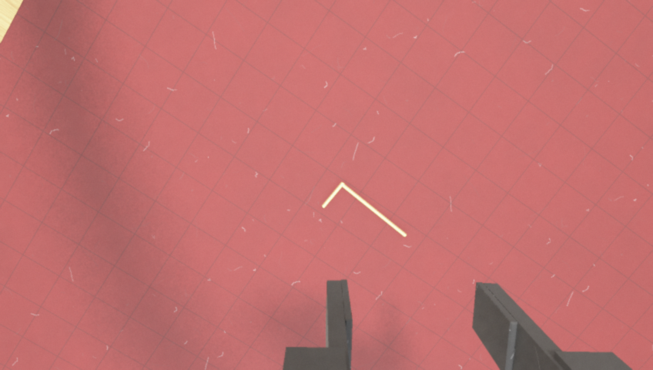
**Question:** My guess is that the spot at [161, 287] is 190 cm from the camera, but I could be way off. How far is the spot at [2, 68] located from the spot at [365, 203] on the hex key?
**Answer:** 30.5 cm

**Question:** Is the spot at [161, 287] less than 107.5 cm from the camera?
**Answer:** Yes

